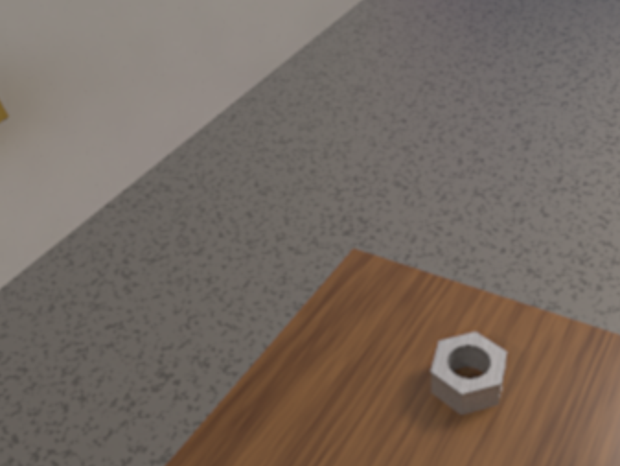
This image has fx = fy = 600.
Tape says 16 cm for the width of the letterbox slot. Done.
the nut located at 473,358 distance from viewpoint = 33.4 cm.
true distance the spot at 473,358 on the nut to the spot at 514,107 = 31 cm.
